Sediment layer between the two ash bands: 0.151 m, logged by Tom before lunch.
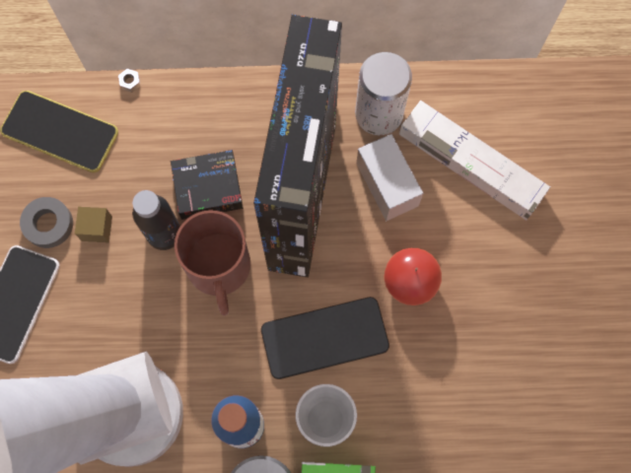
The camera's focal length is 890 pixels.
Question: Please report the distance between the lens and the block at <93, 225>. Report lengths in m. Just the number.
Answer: 1.137

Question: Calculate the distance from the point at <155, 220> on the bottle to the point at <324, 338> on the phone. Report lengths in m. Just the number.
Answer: 0.261

